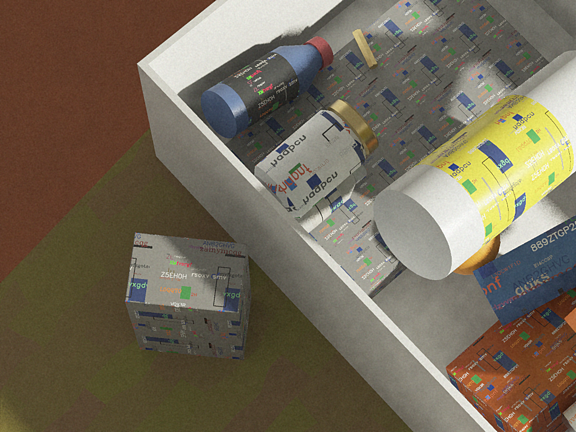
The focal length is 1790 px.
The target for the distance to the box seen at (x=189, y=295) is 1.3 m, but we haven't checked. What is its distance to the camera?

1.55 m

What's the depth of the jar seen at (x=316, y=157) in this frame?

1.58 m

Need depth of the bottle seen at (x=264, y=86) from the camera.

1.65 m

